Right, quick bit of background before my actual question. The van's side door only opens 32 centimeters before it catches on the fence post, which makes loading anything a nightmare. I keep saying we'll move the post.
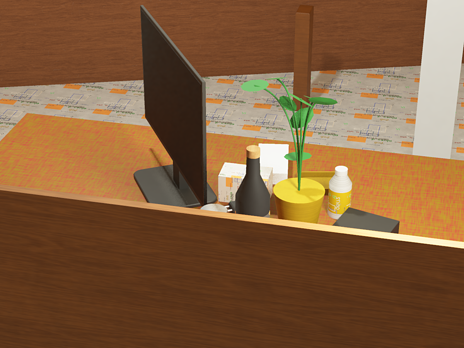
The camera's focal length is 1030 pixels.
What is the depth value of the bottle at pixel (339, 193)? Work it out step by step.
Real size ≈ 5.4 cm
Edge pixels: (328, 191), (351, 193)
Size in the image = sqrt((351 - 328)^2 + (193 - 191)^2) = 23 px
Depth = focal length * real size / size in the image = 1030 * 5.4 / 23 = 241.8 cm
